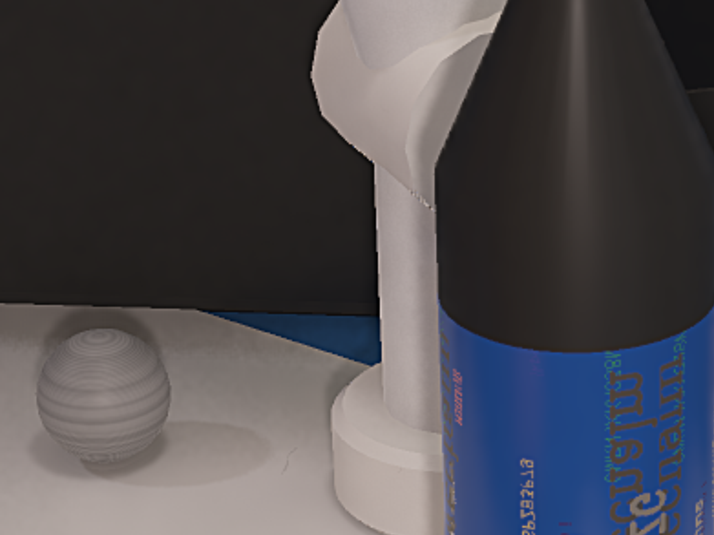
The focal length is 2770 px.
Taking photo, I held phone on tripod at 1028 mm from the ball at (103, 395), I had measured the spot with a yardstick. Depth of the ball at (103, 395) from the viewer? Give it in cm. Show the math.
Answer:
Distance from the camera ≈ 102.8 cm (your figure)
Answer: 102.8 cm
